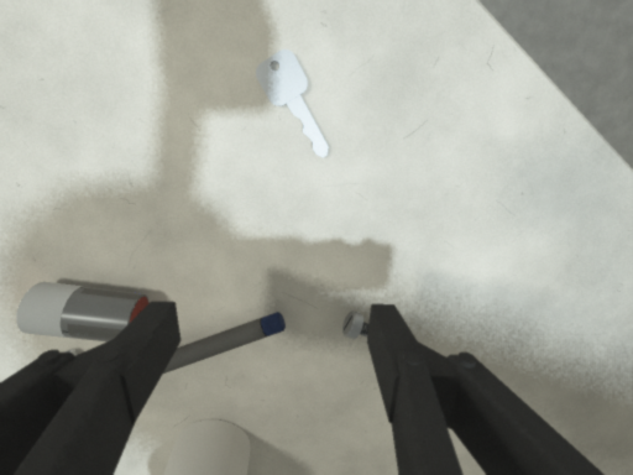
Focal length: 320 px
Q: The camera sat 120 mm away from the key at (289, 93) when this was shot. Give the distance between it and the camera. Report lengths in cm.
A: 12 centimetres
